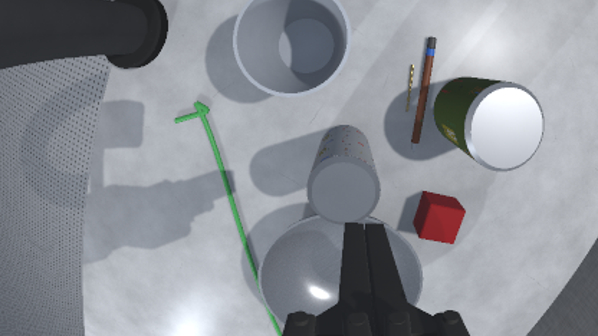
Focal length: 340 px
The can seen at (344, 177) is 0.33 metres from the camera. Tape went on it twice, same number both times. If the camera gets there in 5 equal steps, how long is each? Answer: 0.066 metres
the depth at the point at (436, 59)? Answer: about 0.455 metres
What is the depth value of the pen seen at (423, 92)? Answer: about 0.461 metres
